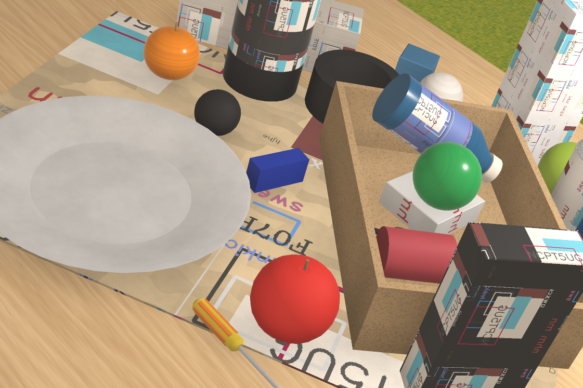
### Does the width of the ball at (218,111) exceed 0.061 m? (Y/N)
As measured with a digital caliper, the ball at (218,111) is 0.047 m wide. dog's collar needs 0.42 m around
N

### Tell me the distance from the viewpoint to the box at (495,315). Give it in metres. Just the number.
0.645

